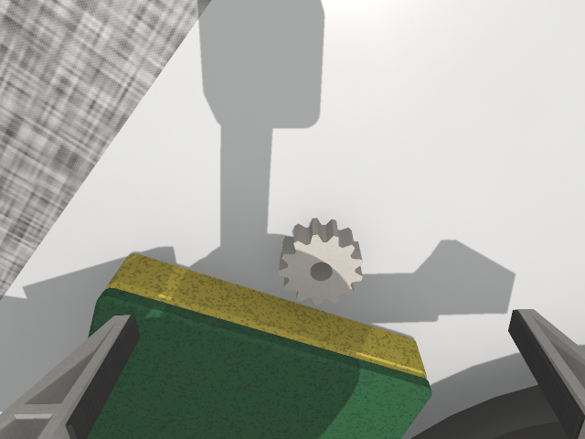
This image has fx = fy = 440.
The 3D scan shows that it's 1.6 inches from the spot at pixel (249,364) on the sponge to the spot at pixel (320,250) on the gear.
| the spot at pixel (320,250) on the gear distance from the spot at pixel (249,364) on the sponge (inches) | 1.6 |
